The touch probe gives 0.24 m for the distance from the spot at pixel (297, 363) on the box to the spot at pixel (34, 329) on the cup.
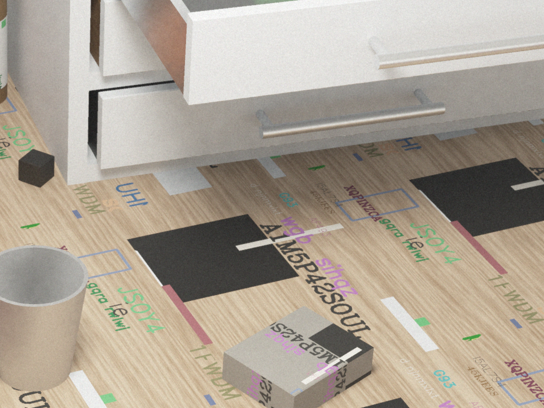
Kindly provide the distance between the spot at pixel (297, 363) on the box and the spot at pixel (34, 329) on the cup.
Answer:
0.24 m
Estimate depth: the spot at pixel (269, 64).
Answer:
It's 1.82 m away.
